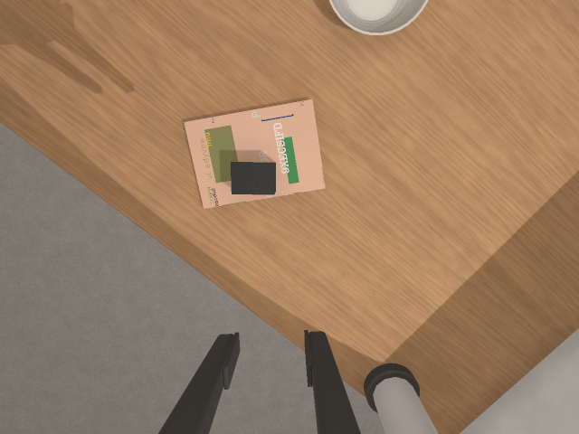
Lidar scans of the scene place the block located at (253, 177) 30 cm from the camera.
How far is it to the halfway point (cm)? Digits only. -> 15
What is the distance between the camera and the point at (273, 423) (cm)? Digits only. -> 115
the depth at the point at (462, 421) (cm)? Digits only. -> 40
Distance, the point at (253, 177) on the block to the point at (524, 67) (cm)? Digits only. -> 32
